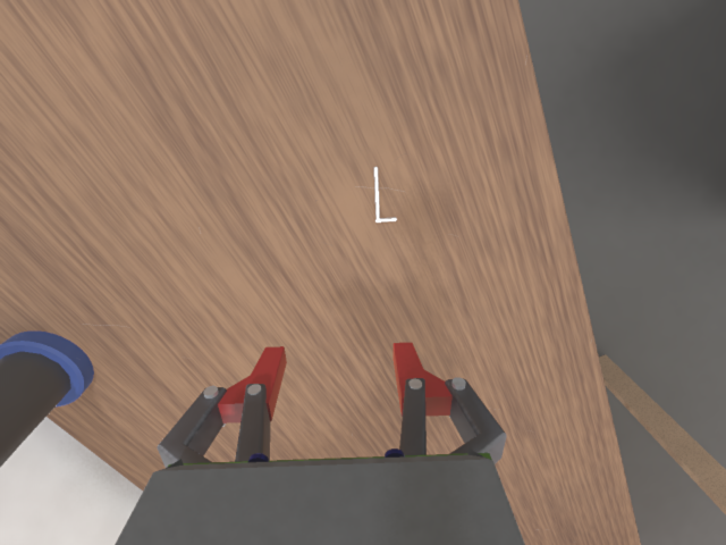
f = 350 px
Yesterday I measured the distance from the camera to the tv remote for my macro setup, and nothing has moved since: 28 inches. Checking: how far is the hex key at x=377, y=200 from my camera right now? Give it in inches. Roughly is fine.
13 inches.
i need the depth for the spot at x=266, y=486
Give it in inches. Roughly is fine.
3 inches.
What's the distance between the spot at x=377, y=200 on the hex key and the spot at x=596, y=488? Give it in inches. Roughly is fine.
23 inches.
